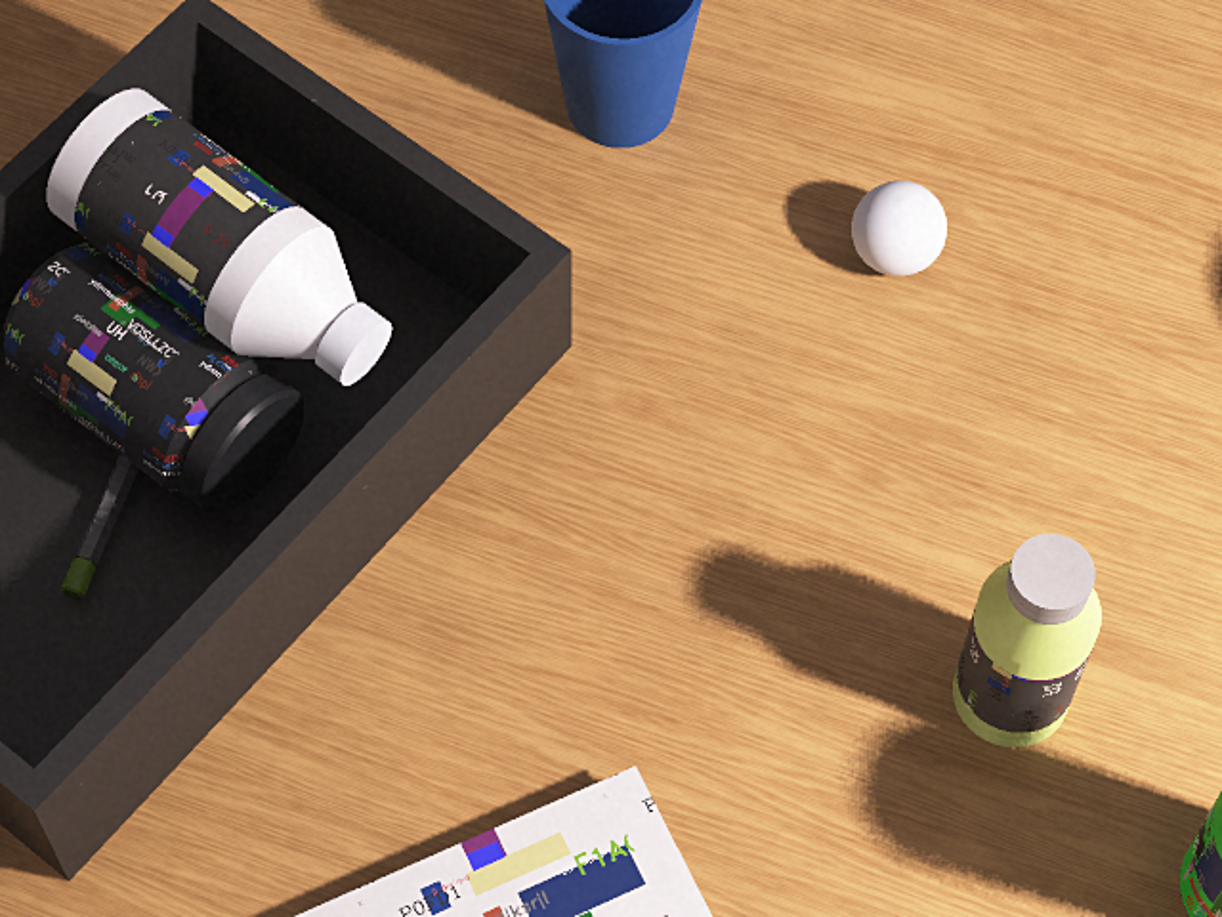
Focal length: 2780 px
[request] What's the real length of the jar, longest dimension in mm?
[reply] ~123 millimeters
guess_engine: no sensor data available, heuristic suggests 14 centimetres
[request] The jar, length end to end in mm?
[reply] ~123 millimeters
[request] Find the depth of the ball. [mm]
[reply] ~1145 millimeters
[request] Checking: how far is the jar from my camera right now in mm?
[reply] ~1075 millimeters
